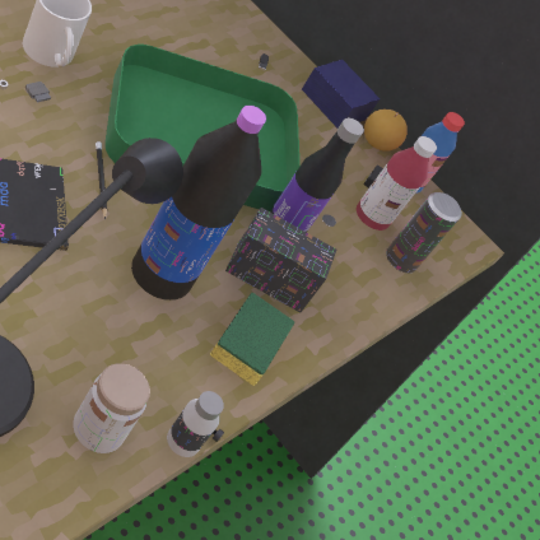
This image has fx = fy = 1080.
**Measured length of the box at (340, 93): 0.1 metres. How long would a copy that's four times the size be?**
0.4 metres

